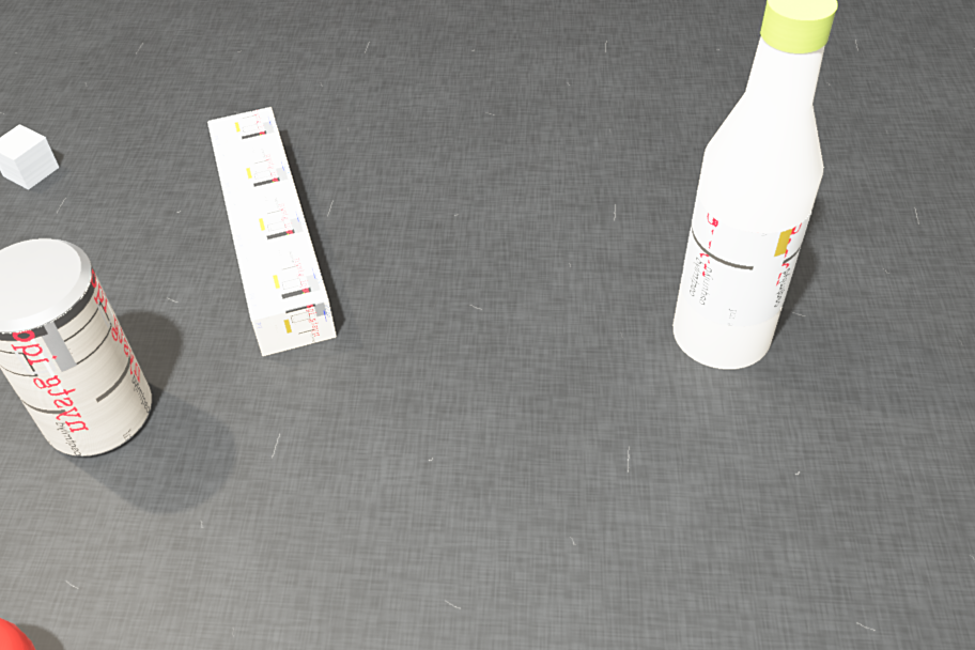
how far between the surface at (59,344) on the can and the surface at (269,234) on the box 17.6 centimeters
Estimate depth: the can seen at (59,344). 50.3 centimeters
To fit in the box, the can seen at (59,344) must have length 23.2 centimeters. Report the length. 13.2 centimeters
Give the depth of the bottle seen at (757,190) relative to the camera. 48.8 centimeters
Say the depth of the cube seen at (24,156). 72.7 centimeters
